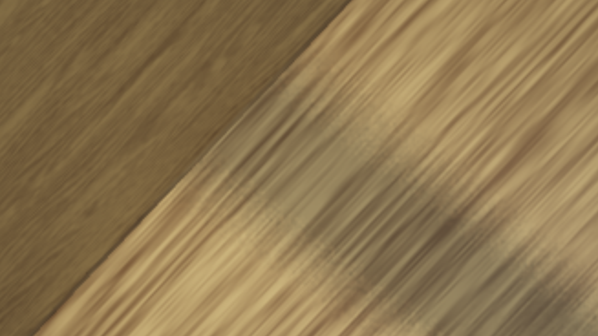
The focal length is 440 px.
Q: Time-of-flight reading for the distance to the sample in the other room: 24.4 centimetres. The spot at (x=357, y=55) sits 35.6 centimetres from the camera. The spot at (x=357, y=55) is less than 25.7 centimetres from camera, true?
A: No
